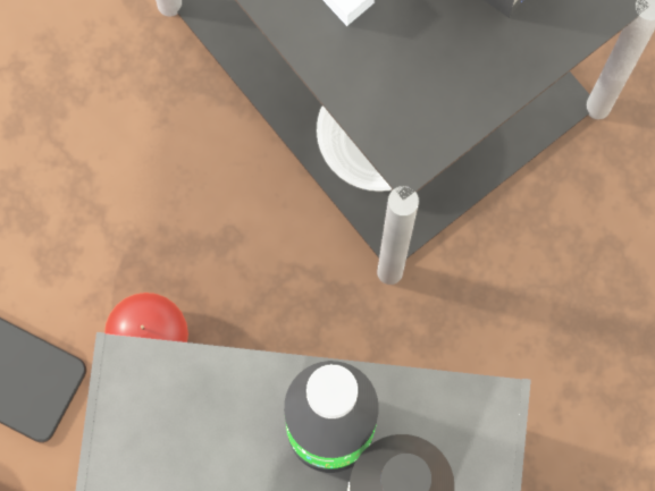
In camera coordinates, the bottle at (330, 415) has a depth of 1.21 metres.
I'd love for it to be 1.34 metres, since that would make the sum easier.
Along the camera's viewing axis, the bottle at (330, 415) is 1.21 metres out.
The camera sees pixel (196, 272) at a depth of 1.74 metres.
